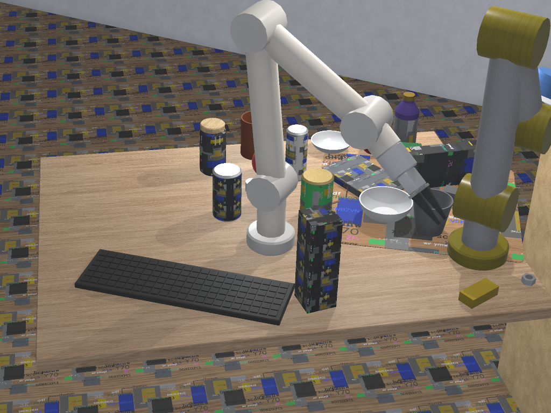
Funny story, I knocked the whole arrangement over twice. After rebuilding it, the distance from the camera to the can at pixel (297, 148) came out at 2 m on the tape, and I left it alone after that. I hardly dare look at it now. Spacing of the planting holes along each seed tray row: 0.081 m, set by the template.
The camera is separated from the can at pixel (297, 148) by 2 m.
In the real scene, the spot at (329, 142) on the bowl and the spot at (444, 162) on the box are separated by 0.29 m, point to point.
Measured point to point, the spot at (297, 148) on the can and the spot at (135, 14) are 2.96 m apart.
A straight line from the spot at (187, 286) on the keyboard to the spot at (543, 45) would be 0.73 m long.
